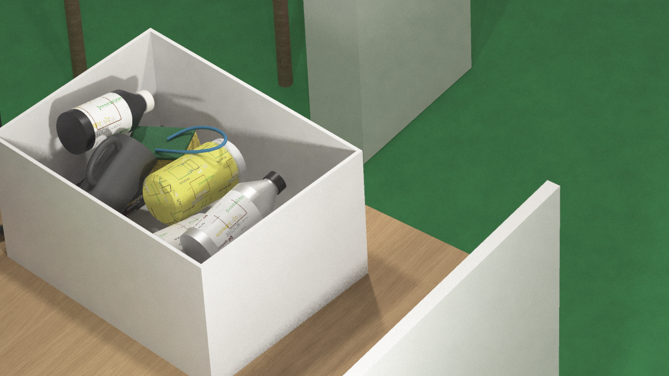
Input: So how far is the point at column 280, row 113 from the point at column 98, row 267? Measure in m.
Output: It comes to 0.32m.
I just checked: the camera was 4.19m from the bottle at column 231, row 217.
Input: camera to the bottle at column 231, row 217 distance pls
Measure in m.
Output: 4.19m.
